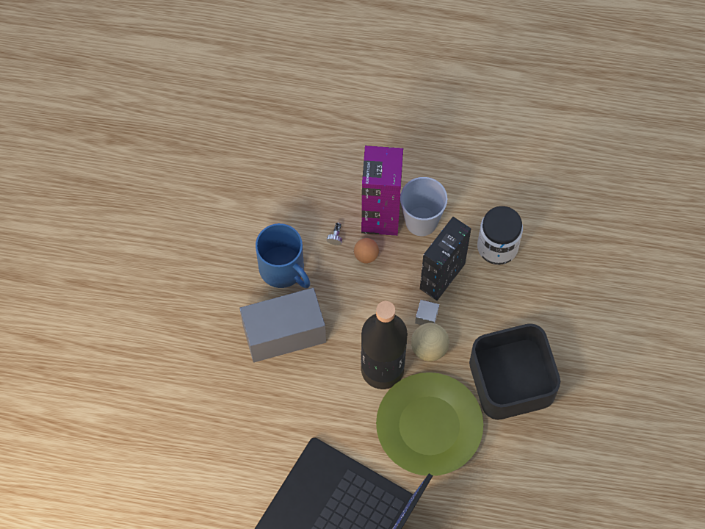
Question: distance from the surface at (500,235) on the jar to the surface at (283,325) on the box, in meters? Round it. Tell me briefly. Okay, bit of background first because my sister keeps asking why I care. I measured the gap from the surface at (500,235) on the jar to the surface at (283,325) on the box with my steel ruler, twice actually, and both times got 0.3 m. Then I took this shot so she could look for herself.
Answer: According to the information above, 0.3 m.

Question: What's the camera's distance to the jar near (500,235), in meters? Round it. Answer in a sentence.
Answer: The depth is 2.1 m.

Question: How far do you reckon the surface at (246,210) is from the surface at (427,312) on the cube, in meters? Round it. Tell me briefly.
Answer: 0.3 m

